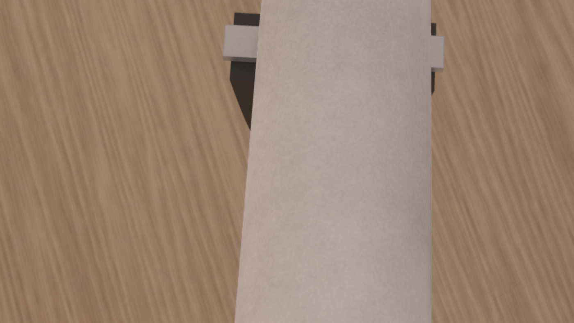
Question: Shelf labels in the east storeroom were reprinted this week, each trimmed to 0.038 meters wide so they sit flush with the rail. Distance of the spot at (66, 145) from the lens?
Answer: 1.914 meters

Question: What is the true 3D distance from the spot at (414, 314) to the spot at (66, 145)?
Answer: 1.594 meters

